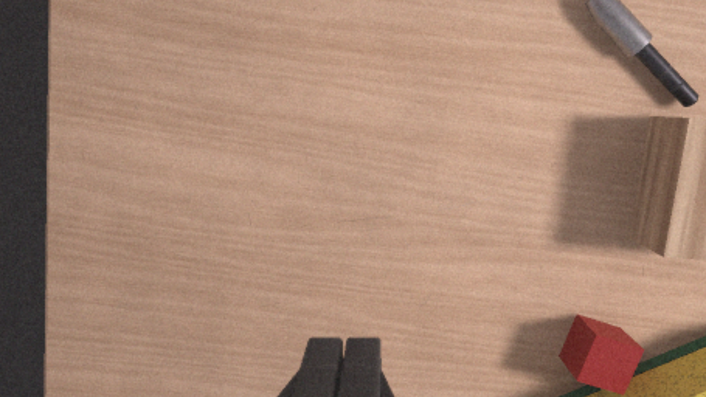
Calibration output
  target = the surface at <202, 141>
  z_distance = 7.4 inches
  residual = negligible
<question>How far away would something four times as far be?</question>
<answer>29.6 inches.</answer>
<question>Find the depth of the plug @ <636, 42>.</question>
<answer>6.6 inches.</answer>
